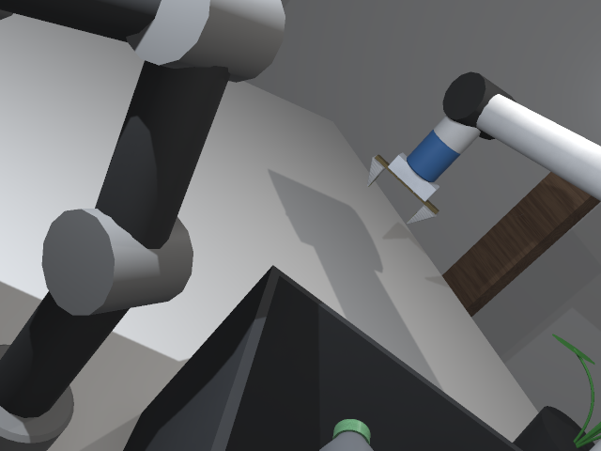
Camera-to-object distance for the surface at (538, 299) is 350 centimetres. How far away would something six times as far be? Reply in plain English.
That would be 2100 centimetres.
